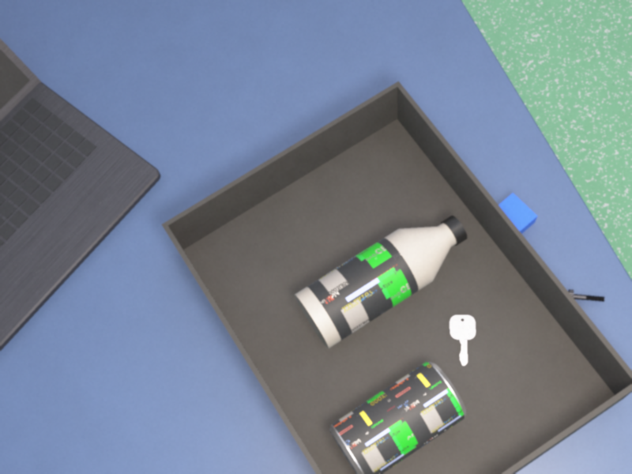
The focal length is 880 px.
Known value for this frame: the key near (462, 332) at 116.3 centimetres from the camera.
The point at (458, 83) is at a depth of 131.1 centimetres.
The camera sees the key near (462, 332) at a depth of 116.3 centimetres.
